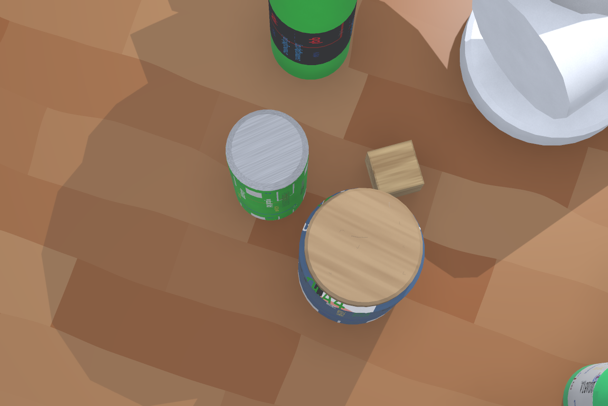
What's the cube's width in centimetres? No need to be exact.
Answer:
The cube has a width of 4 centimeters.
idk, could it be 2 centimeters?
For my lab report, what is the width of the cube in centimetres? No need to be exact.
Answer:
The cube has a width of 4 centimeters.
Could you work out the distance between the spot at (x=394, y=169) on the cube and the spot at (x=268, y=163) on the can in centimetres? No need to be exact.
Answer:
Going straight from the spot at (x=394, y=169) on the cube to the spot at (x=268, y=163) on the can covers 14 centimeters.
